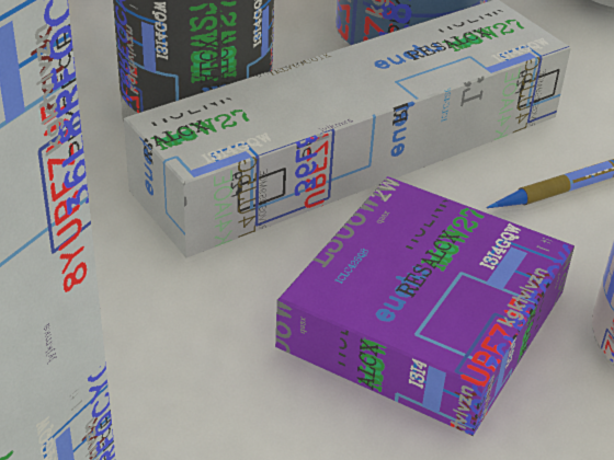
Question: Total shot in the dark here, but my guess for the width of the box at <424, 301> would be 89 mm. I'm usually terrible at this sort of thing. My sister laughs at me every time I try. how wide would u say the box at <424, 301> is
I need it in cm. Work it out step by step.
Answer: Depth ≈ 42.0 cm
Edges: (321, 250), (529, 343)
Size in the image = √((529 - 321)² + (343 - 250)²) = 228 px
Focal length ≈ 1170 px
Actual size = depth · size in the image / focal length = 42.0 · 228 / 1170 = 8.2 cm
